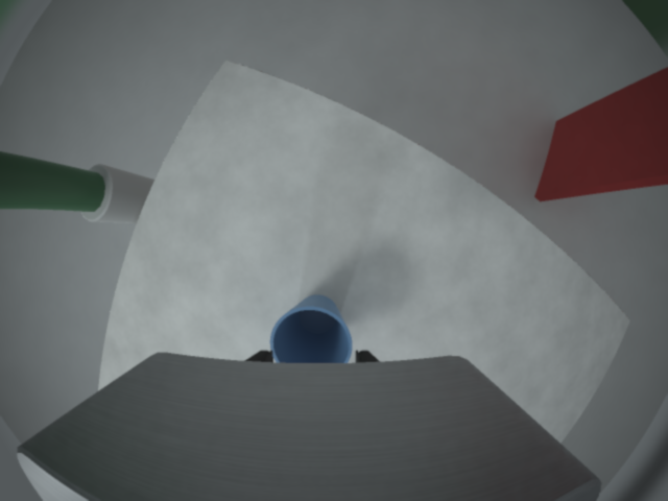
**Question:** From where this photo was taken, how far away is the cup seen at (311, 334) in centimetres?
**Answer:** 32.7

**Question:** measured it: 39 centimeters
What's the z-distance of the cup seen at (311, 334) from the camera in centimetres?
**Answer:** 39

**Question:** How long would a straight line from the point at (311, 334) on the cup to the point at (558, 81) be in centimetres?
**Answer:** 240.3

